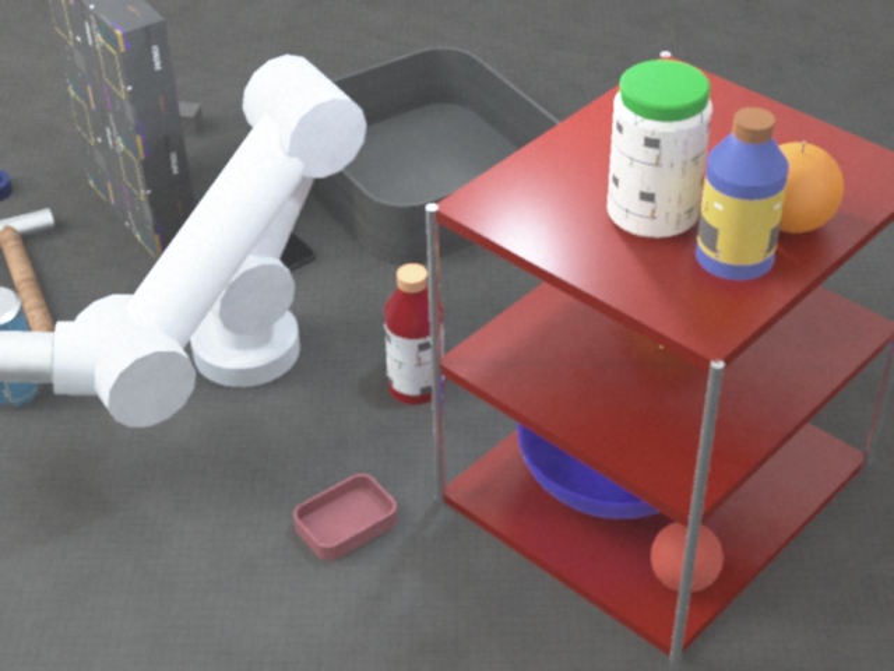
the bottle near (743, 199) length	5 inches.
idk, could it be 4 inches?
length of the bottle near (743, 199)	5 inches.
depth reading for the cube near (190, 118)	77 inches.
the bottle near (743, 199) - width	2 inches.
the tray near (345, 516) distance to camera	58 inches.
